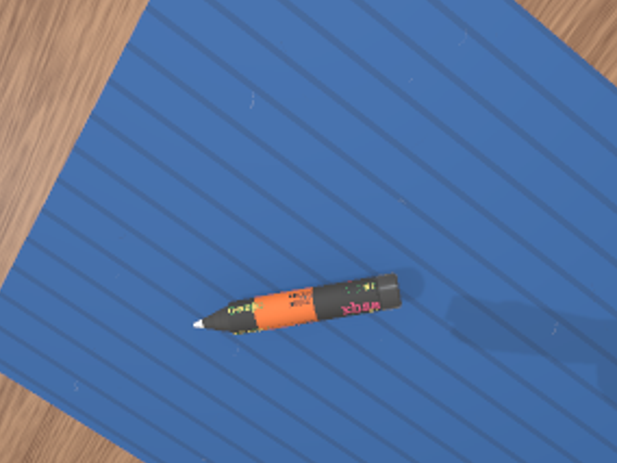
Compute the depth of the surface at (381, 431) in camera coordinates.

Approx. 240 millimetres

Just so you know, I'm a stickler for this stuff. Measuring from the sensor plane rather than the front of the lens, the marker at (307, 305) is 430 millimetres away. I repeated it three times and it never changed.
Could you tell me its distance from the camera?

430 millimetres

